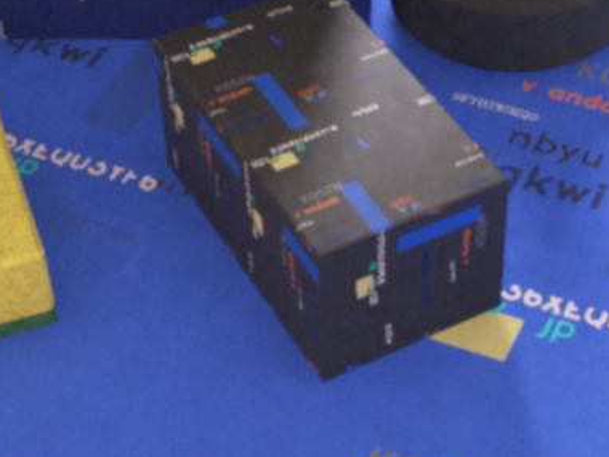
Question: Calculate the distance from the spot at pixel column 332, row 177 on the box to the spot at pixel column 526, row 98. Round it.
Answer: Approximately 14 centimeters.

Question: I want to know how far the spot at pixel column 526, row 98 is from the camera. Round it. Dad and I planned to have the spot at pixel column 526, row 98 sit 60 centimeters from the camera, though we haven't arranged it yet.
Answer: Approximately 66 centimeters.

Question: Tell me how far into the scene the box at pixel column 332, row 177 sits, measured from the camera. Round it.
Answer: Approximately 54 centimeters.

